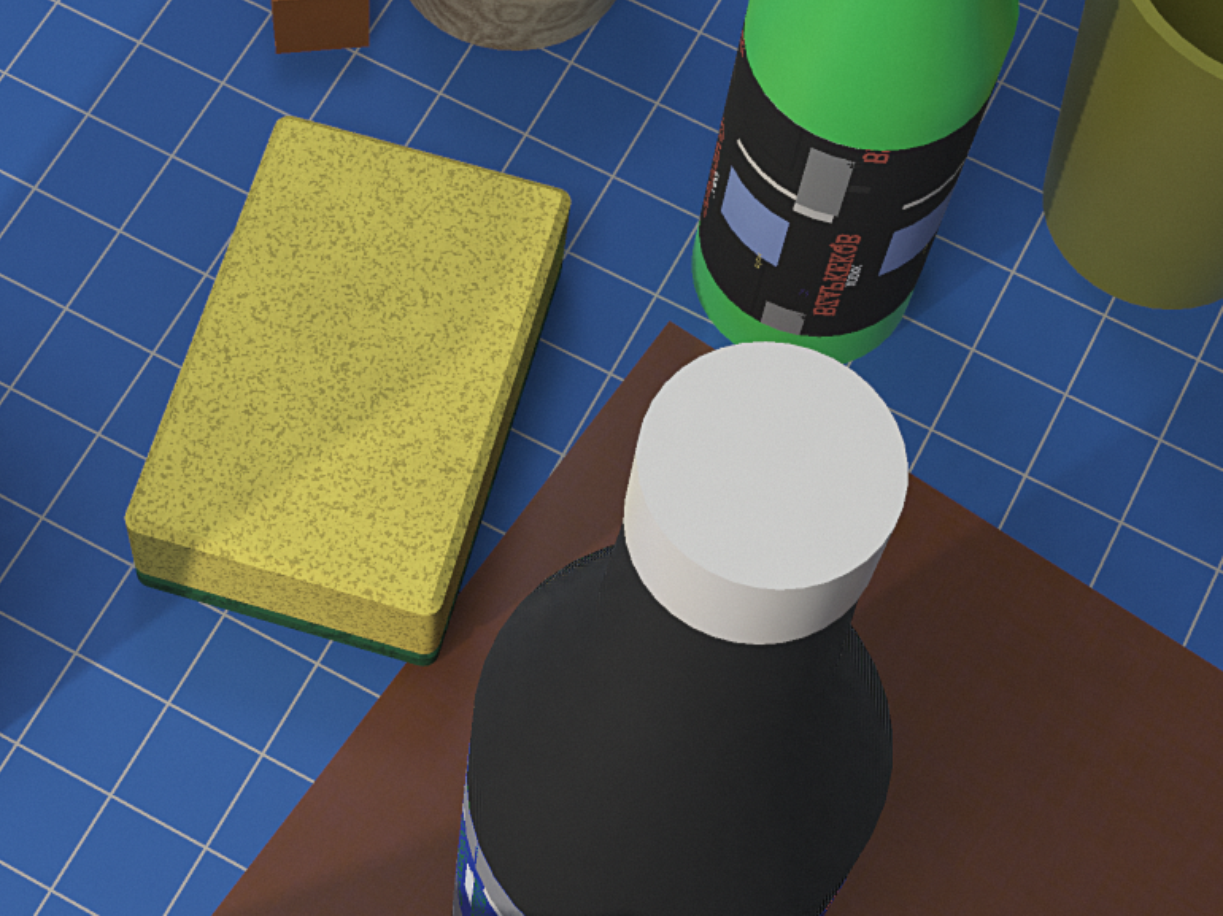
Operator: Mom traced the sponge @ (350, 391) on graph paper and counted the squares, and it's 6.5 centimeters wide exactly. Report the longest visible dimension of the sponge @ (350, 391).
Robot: It's 10.1 centimeters long.
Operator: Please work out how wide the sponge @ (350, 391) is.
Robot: 6.5 centimeters wide.
